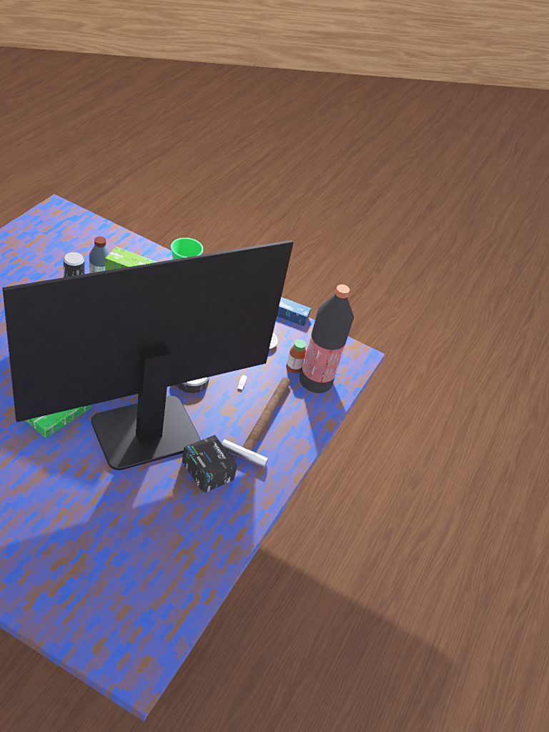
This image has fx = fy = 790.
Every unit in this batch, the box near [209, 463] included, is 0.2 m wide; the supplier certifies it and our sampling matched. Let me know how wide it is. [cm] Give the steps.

Real size = 20.0 cm (as stated)
So the width is 20.0 cm.
